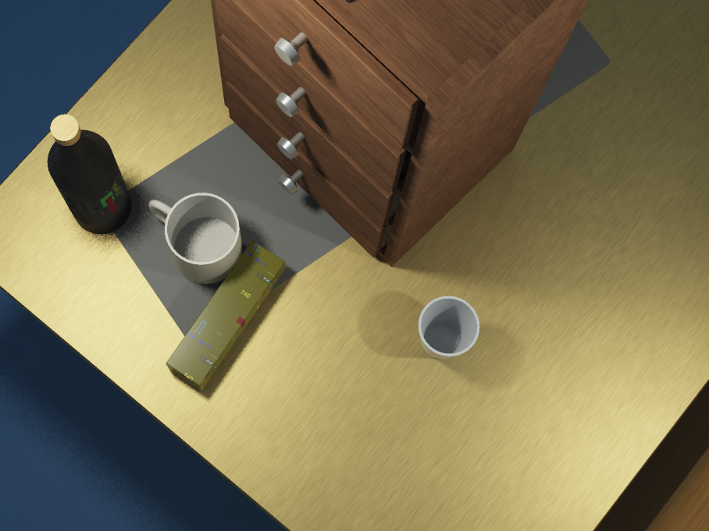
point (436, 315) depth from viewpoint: 1.7 meters
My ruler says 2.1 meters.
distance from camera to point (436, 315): 2.1 meters
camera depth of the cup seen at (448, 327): 2.1 meters
